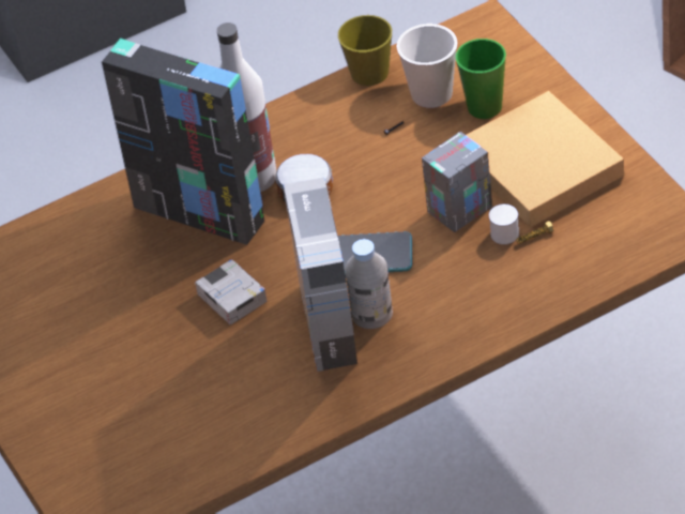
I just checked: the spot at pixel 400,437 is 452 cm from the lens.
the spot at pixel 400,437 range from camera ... 452 cm
